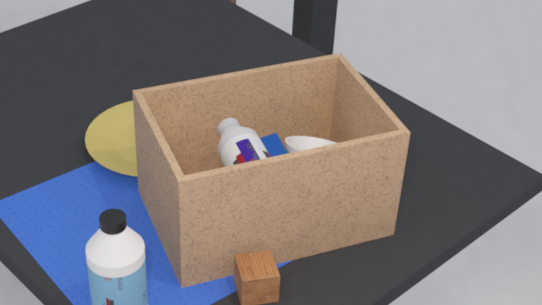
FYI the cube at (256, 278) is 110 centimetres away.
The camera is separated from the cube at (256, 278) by 110 centimetres.
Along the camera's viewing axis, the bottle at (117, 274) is 102.8 centimetres out.
